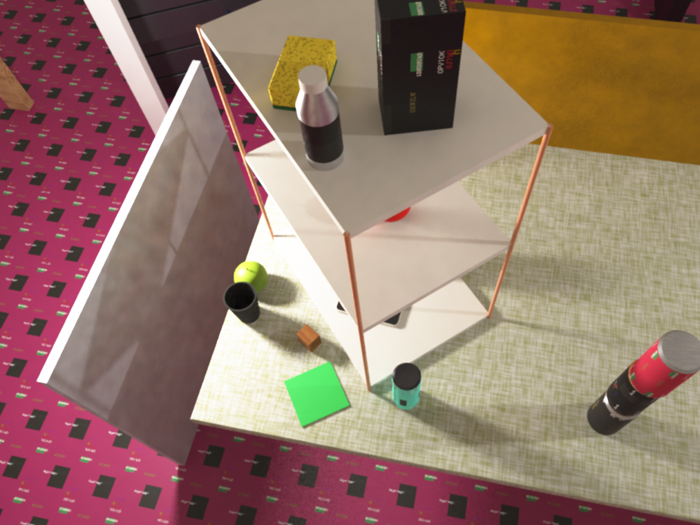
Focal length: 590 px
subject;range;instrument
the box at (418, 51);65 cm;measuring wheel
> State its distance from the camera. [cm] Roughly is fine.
Based on your figure, 65 cm.
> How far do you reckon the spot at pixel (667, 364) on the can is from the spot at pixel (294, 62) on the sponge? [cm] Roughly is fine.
66 cm
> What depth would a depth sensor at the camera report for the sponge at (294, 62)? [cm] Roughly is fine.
The camera is 79 cm from the sponge at (294, 62).
